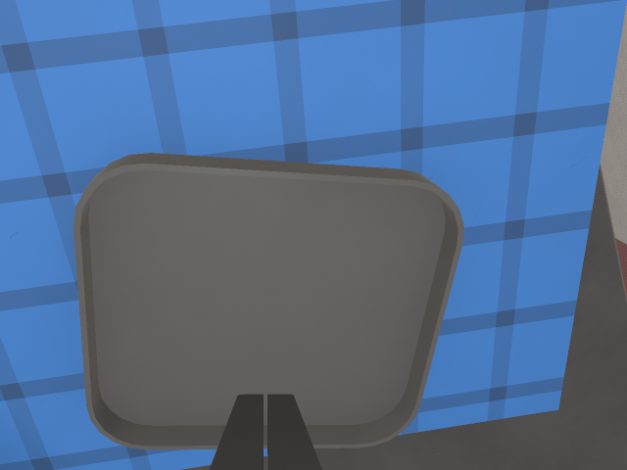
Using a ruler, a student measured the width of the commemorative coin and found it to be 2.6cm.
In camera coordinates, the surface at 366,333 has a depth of 27cm.
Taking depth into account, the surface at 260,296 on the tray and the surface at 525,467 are 22cm apart.
